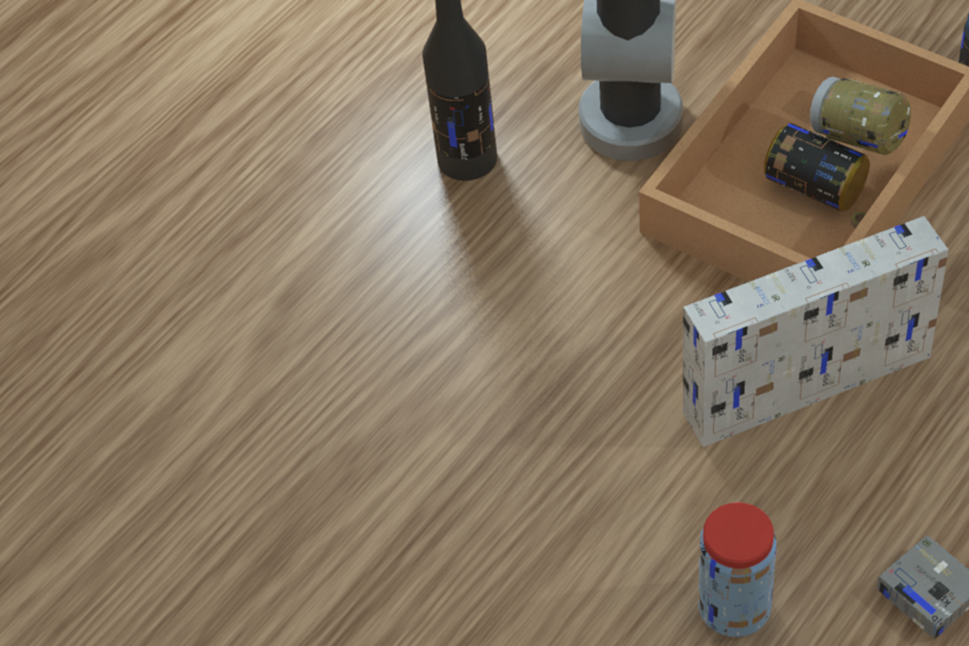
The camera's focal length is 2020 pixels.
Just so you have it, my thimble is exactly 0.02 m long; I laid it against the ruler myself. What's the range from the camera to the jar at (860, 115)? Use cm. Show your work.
Actual size: about 11.7 cm
Edge pixels: (813, 100), (908, 128)
Size in the image = sqrt((908 - 813)^2 + (128 - 100)^2) = 99 px
Depth = focal length * actual size / size in the image = 2020 * 11.7 / 99 = 238.7 cm
